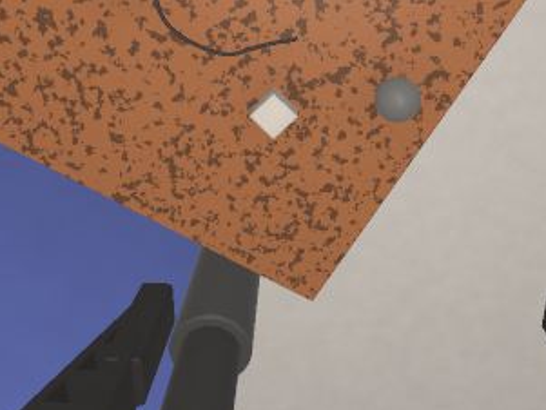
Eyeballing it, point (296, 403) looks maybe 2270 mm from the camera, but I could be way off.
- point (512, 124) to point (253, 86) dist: 1153 mm
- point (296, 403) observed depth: 1833 mm
